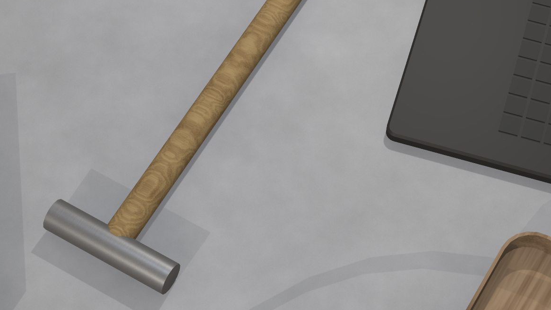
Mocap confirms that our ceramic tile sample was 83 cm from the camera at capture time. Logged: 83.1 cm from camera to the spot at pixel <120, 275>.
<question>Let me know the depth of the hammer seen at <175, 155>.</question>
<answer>84.8 cm from the camera.</answer>
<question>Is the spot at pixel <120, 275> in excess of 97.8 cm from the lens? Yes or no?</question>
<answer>No.</answer>
